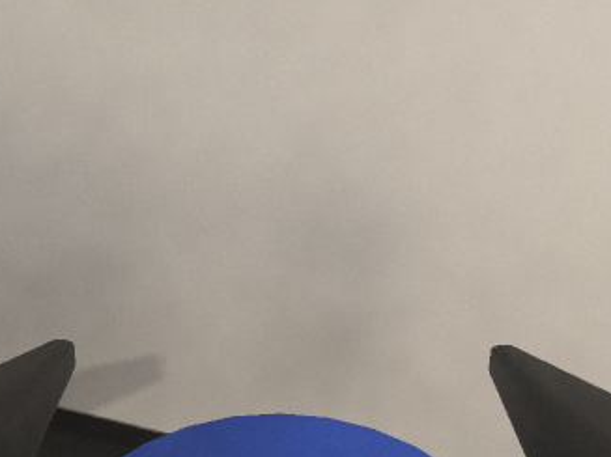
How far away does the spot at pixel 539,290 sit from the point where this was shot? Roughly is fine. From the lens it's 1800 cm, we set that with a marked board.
1800 cm can't be right. It looks like about 21 cm.
